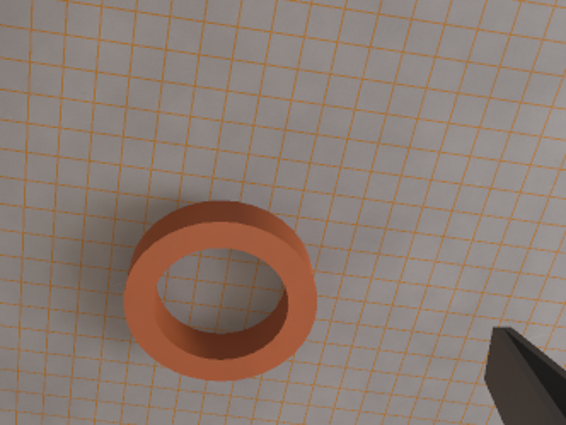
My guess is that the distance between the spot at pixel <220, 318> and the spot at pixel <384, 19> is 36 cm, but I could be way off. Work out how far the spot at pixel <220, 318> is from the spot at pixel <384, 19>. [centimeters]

19.9 cm.

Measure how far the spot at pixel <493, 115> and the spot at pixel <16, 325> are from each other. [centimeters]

30 cm.

